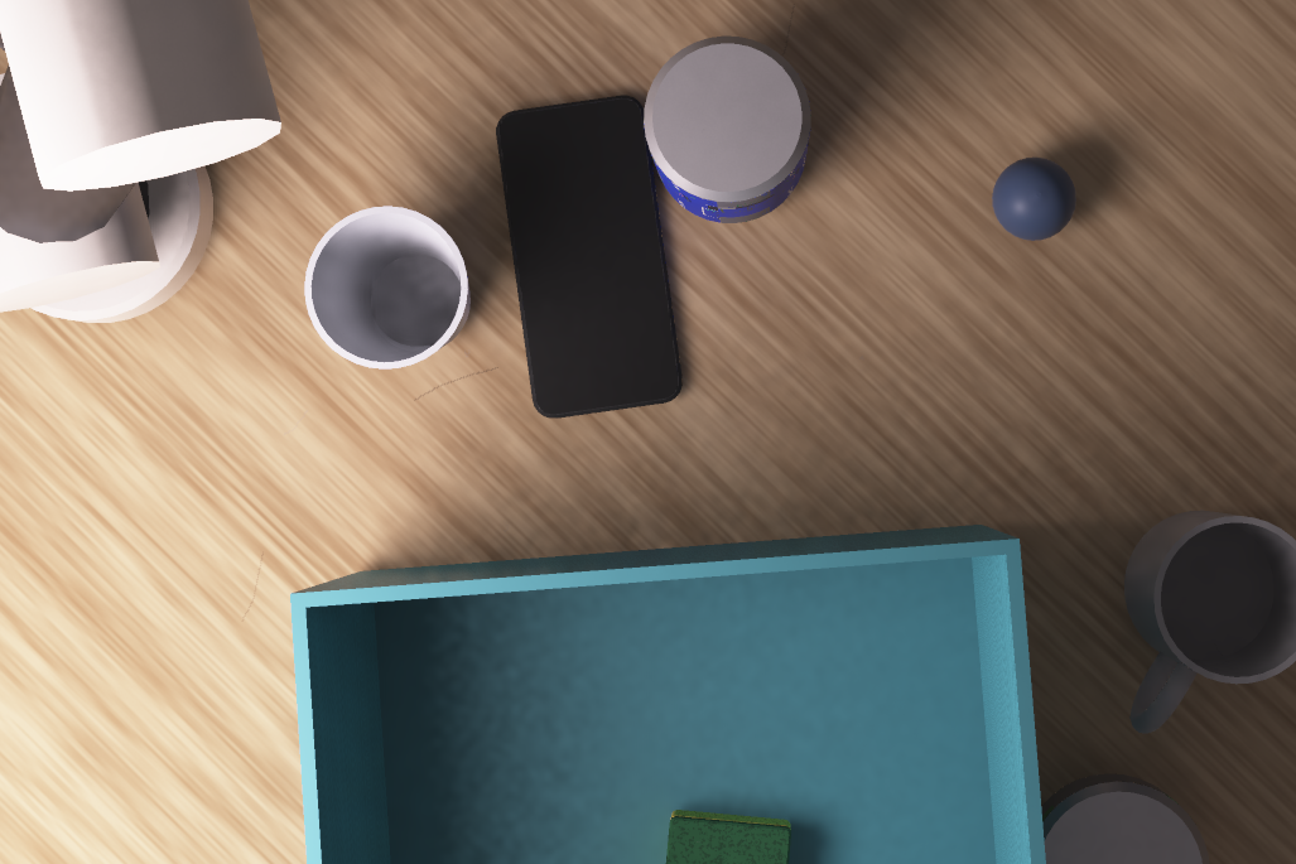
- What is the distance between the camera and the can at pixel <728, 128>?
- approx. 1.04 metres
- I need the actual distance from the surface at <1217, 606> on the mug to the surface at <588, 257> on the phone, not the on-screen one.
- approx. 0.345 metres
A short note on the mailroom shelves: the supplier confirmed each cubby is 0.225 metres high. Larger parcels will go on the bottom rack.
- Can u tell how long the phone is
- approx. 0.15 metres
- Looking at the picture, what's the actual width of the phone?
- approx. 0.072 metres
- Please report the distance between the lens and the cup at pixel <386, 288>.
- approx. 1.142 metres
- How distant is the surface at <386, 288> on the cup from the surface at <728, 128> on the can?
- approx. 0.208 metres
